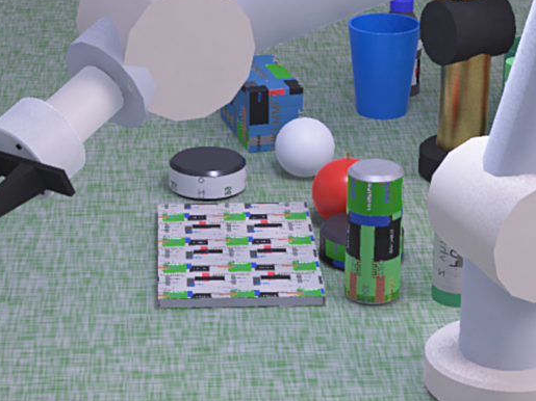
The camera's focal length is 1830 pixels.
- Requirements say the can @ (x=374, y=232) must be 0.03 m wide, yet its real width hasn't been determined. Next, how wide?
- roughly 0.05 m
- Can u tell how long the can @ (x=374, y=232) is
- roughly 0.14 m
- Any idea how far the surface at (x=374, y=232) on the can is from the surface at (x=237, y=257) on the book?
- roughly 0.17 m
